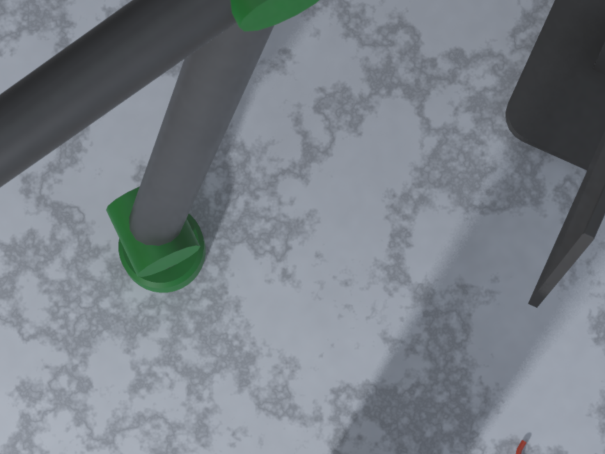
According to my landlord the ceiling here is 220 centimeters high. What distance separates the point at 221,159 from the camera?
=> 170.1 centimeters
